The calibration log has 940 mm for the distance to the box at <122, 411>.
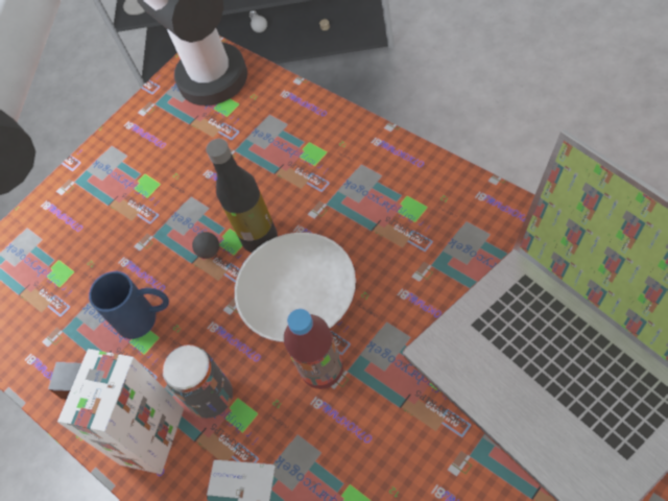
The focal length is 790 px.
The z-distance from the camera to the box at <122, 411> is 940 mm.
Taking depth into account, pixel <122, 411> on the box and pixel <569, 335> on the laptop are 586 mm apart.
